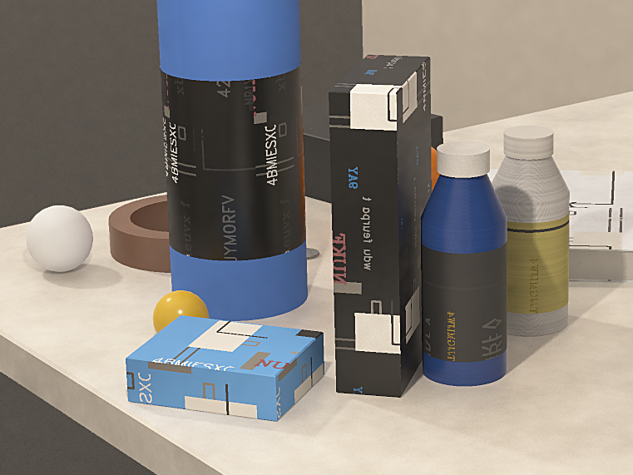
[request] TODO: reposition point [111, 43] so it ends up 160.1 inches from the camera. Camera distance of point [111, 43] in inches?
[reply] 197.5
